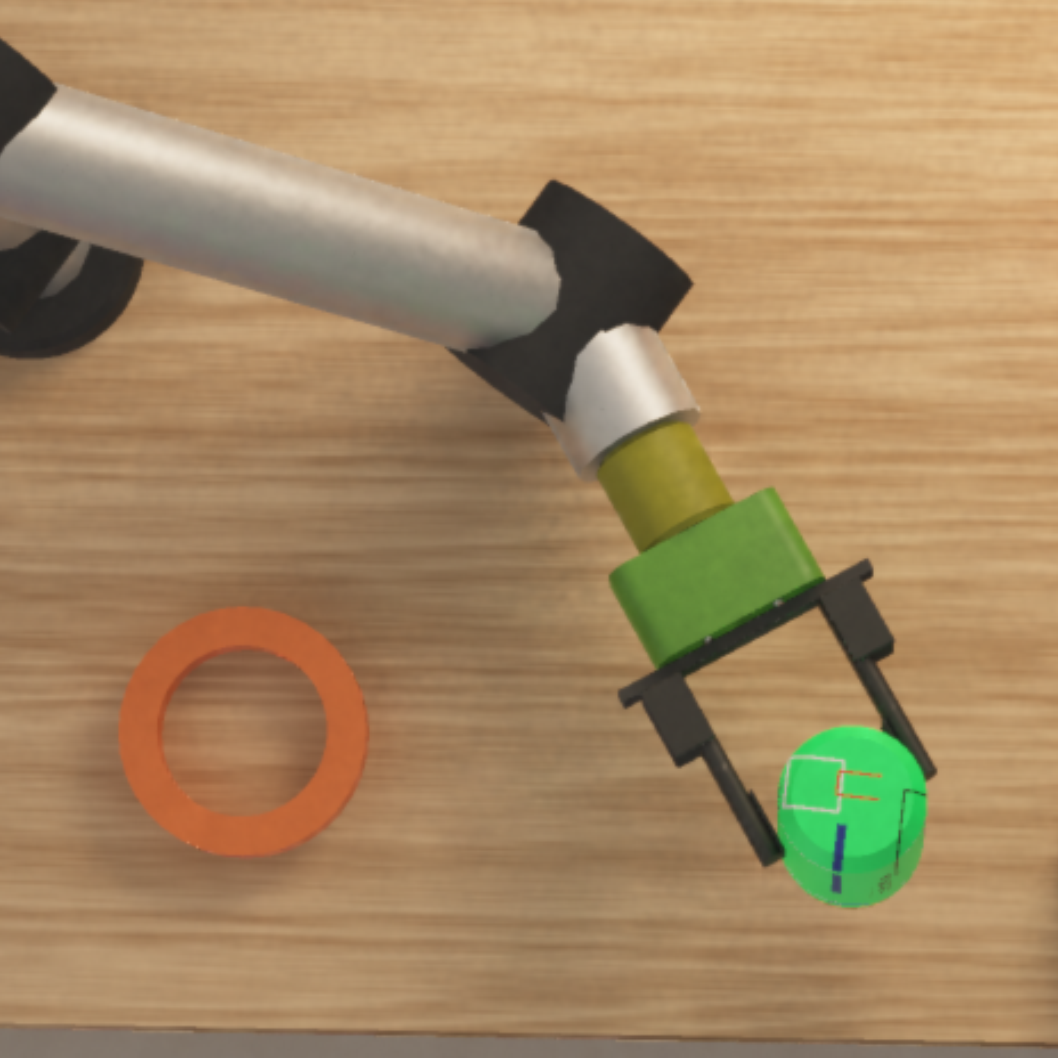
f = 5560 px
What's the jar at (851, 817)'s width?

0.06 meters

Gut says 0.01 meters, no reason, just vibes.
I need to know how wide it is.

0.06 meters

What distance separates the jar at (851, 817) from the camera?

2.31 meters

